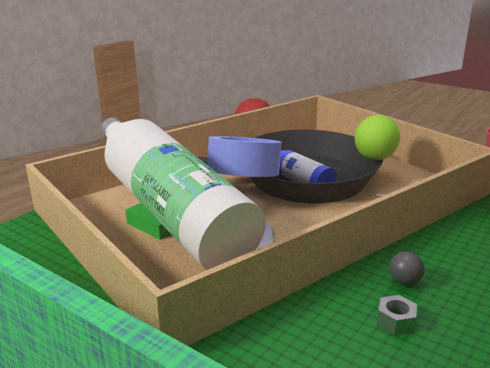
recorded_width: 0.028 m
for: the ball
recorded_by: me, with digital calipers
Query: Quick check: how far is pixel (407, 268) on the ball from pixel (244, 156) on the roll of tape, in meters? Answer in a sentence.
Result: The 3D distance between pixel (407, 268) on the ball and pixel (244, 156) on the roll of tape comes to 0.192 metres.
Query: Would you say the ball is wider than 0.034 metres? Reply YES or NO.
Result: NO.
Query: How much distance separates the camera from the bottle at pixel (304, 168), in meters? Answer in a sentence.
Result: The distance from the camera to the bottle at pixel (304, 168) is 0.617 metres.
